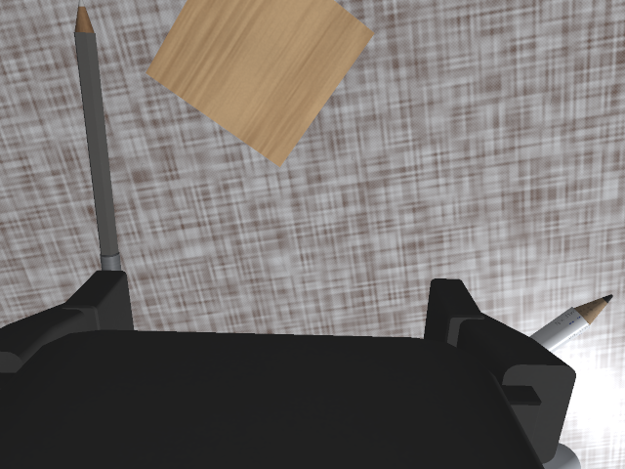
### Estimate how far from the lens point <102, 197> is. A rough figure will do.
24 centimeters

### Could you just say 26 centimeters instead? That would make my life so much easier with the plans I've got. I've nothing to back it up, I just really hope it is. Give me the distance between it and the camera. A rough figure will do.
24 centimeters

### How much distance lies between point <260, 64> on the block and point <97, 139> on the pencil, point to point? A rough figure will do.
10 centimeters

